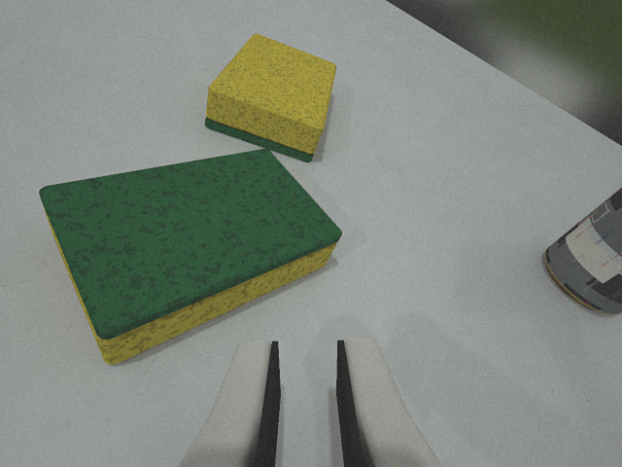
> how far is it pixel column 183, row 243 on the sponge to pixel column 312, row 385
~7 cm
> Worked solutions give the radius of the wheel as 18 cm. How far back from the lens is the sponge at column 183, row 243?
About 12.3 cm.
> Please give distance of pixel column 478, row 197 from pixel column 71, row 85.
Around 27.8 cm, point to point.
